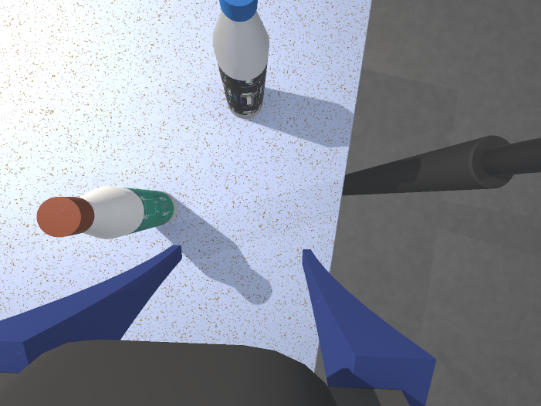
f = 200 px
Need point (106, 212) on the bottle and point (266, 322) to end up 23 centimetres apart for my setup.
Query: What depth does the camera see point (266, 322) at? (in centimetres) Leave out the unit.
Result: 33.1
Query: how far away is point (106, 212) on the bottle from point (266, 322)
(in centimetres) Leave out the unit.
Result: 27.7
